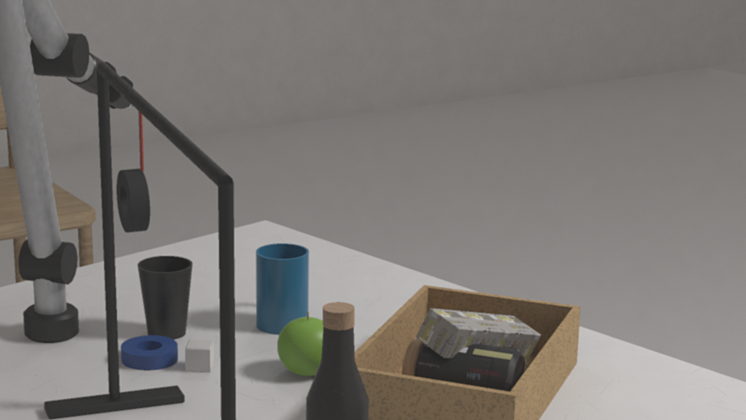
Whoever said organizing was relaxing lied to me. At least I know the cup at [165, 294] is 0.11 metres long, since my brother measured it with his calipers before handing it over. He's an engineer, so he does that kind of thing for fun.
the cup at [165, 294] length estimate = 0.11 metres
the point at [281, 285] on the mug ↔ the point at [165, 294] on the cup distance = 0.15 metres
